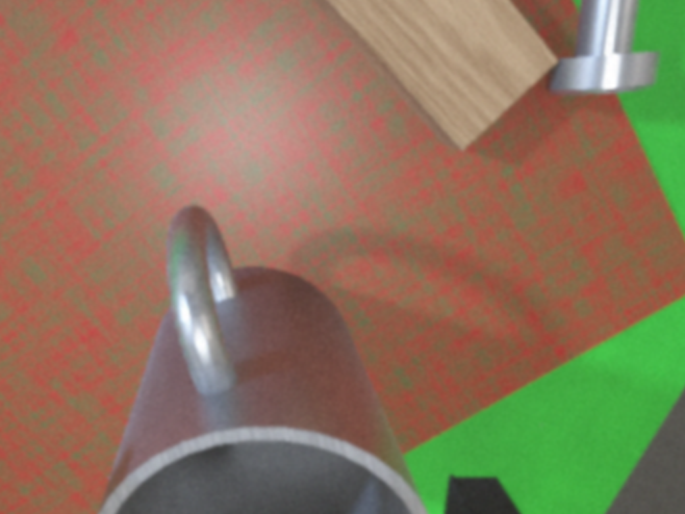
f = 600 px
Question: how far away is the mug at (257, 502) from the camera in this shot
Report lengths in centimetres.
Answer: 20.9 cm

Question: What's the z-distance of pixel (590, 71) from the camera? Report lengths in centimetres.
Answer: 20 cm

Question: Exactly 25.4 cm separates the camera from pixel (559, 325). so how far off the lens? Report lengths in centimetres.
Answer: 25.4 cm

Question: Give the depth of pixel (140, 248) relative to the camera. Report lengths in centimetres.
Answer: 21.7 cm

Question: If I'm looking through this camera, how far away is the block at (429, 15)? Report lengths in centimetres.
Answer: 19.4 cm

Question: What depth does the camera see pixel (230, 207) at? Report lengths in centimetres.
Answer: 21.9 cm

